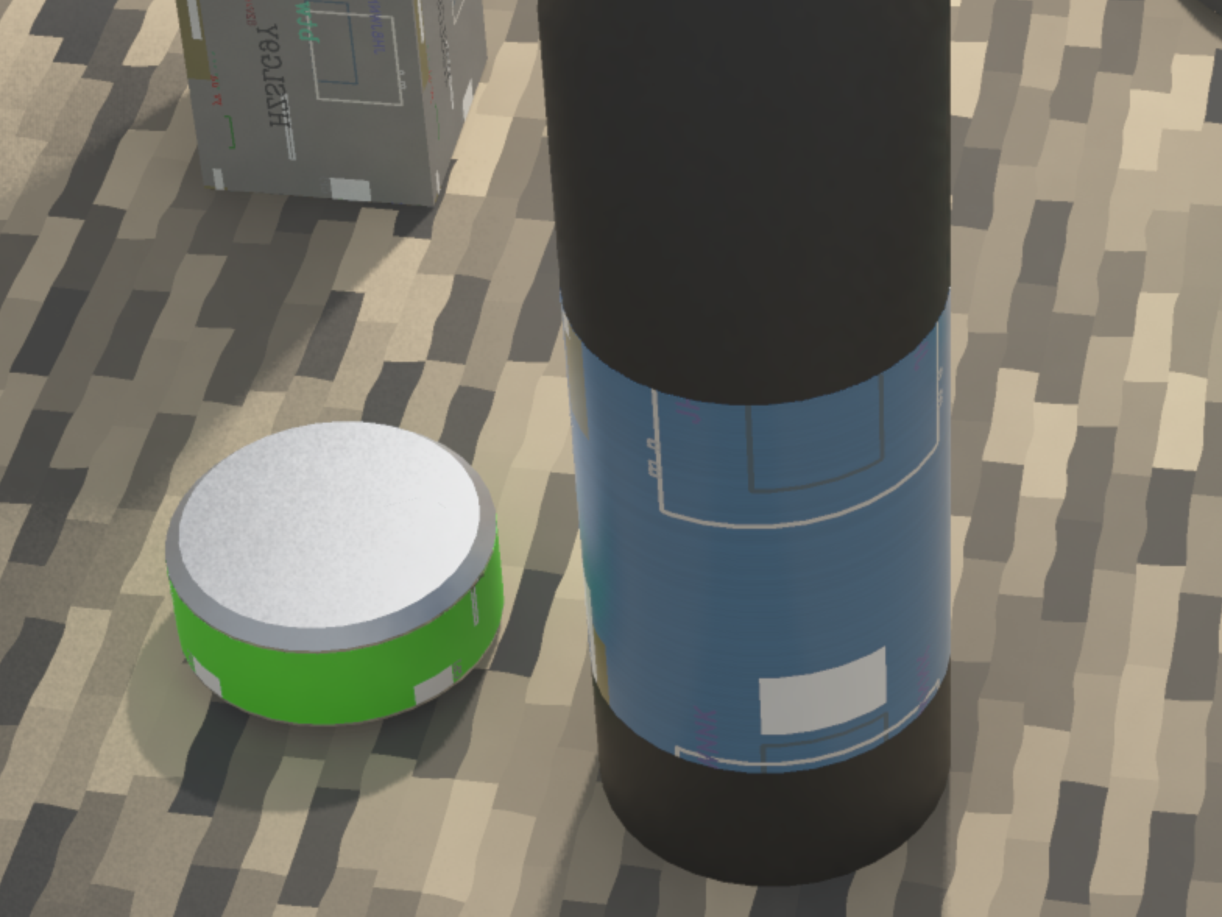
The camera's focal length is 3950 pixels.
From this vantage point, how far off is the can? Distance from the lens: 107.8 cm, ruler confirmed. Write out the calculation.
Depth ≈ 107.8 cm (as stated)
Answer: 107.8 cm
